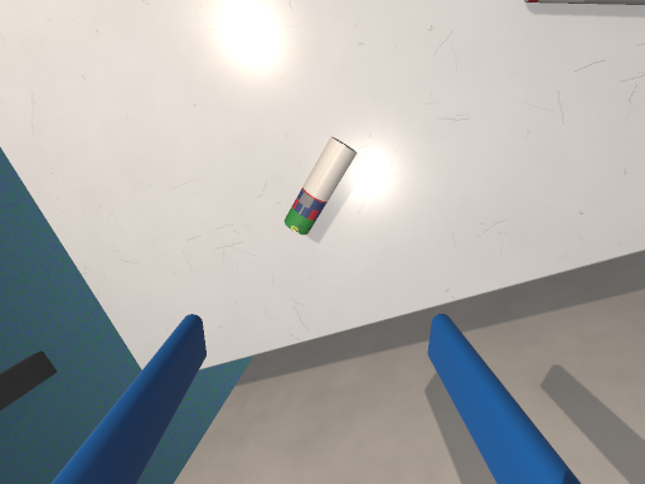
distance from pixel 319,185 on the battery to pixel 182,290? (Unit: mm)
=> Approximately 172mm.
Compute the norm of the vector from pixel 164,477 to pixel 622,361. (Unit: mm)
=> Approximately 2352mm.
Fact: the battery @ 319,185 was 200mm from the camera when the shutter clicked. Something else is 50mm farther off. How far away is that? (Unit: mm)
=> 250mm.
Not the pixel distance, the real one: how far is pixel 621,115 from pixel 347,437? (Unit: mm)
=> Approximately 319mm.
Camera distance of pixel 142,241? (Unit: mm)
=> Approximately 266mm.
